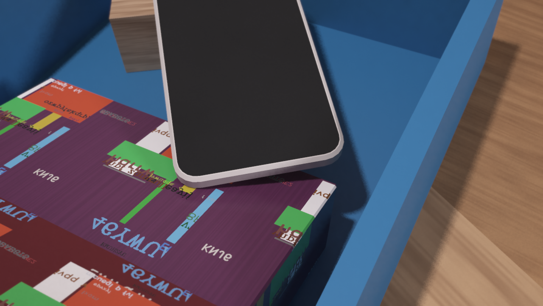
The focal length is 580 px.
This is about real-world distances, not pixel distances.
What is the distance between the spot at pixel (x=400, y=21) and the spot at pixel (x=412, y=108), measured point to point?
about 2.3 inches
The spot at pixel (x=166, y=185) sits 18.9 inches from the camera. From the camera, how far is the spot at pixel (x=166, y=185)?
18.9 inches
